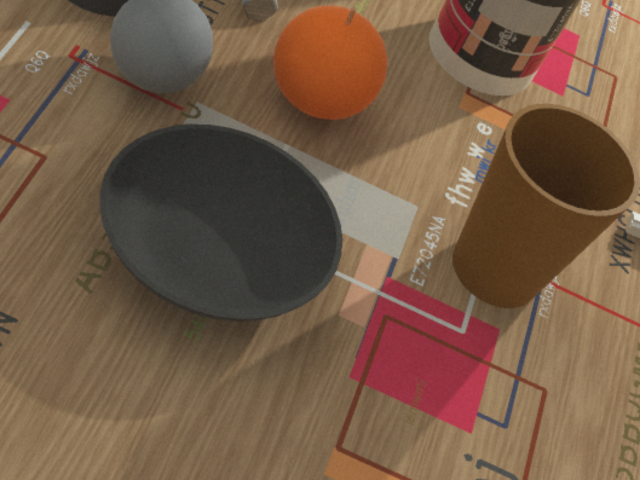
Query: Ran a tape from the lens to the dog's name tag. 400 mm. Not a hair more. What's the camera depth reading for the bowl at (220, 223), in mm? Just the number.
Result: 589
